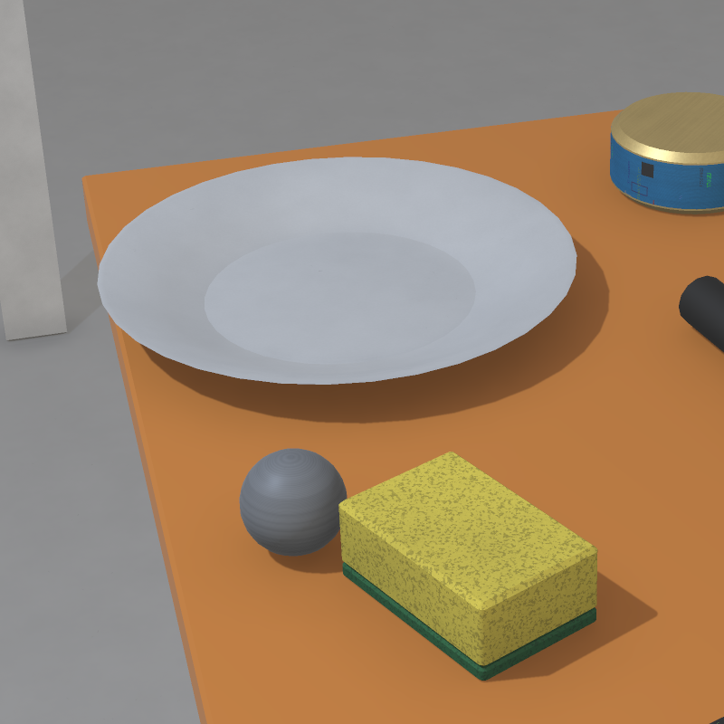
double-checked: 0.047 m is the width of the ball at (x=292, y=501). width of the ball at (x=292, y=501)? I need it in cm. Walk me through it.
Physical span ≈ 4.7 cm (from the question)
Answer: 4.7 cm
